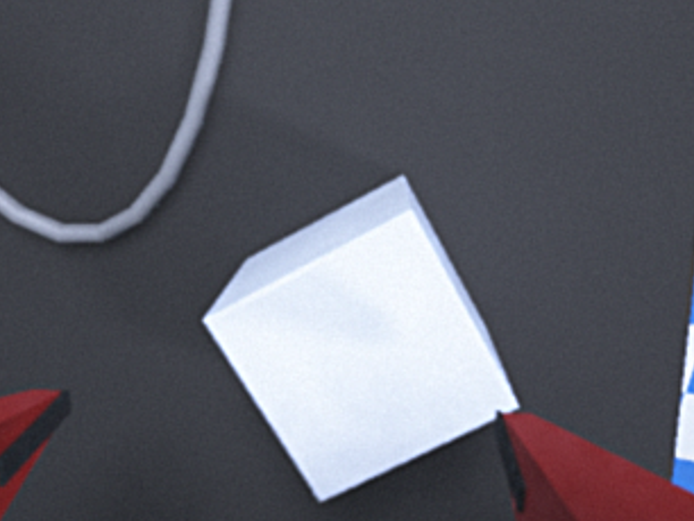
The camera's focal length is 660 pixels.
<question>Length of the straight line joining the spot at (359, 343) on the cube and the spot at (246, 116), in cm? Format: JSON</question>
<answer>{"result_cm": 7.3}</answer>
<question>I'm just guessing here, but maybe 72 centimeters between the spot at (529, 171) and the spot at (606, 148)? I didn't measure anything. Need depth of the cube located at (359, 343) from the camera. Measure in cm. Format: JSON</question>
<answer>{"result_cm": 13.7}</answer>
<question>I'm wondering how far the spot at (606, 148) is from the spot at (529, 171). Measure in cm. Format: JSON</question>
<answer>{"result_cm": 2.1}</answer>
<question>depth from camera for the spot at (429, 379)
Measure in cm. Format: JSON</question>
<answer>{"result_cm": 13.8}</answer>
